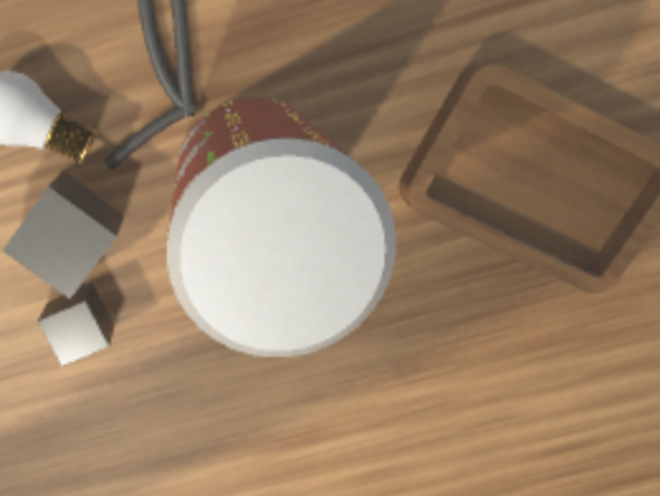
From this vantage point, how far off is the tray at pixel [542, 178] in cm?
34.5 centimetres
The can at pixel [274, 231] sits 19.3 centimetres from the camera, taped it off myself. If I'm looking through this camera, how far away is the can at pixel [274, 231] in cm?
19.3 centimetres
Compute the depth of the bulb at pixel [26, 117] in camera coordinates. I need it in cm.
25.6 centimetres
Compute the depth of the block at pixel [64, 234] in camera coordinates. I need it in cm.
26.4 centimetres
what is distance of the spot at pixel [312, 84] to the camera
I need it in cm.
29.7 centimetres
